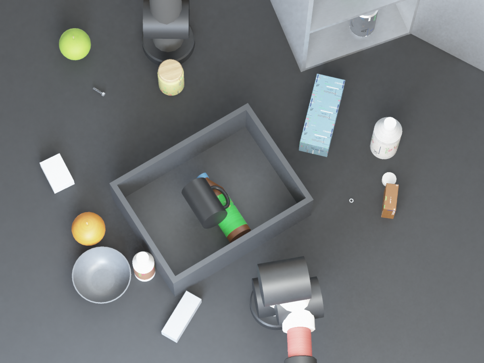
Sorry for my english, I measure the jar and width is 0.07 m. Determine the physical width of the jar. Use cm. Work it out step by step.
True size = 7.0 cm (as stated)
There's nothing to calculate: the width is 7.0 cm.
